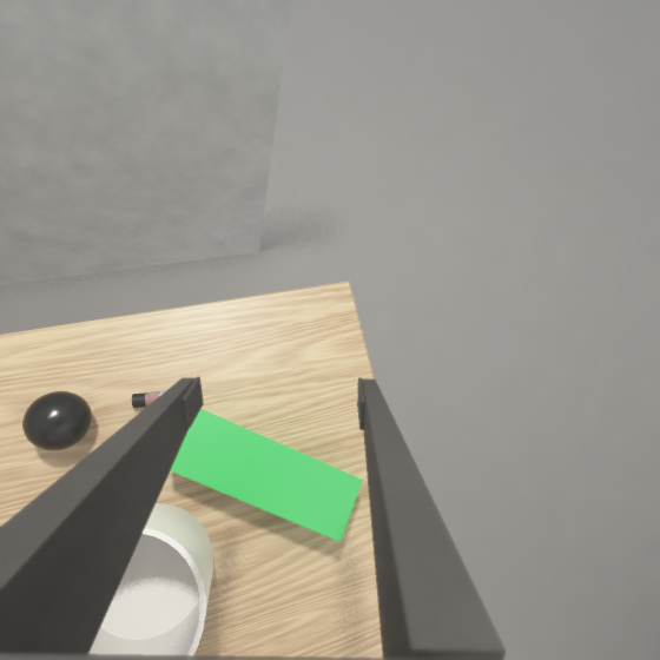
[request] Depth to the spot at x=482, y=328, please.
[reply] around 109.9cm
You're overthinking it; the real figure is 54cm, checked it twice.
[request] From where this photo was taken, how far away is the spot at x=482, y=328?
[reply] 54cm
